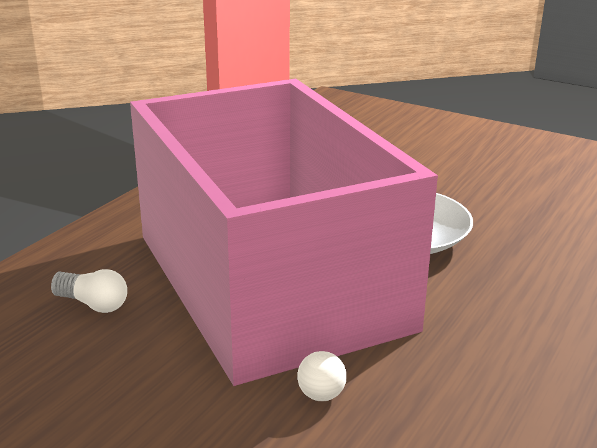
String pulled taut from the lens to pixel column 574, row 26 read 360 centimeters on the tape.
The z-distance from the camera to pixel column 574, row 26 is 360 centimeters.
